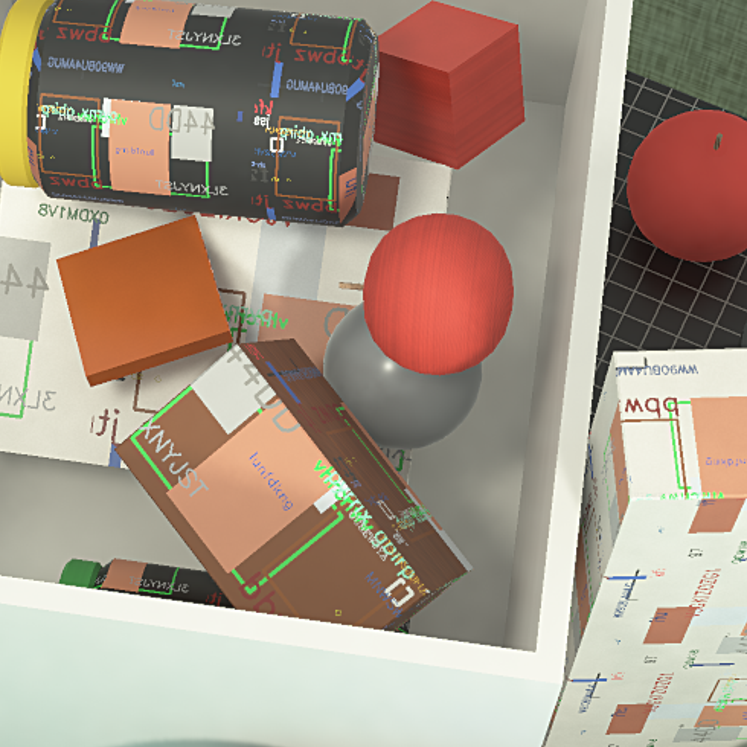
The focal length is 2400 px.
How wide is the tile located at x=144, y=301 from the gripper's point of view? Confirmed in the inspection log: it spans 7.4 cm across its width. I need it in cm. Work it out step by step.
Real size = 7.4 cm (your figure)
Answer: 7.4 cm
